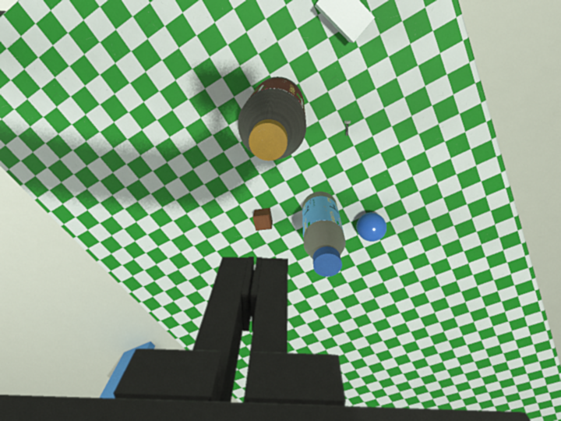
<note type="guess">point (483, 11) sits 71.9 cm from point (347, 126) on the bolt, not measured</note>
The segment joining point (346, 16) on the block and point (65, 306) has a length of 196.1 cm.
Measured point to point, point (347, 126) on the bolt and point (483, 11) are 98.4 cm apart.
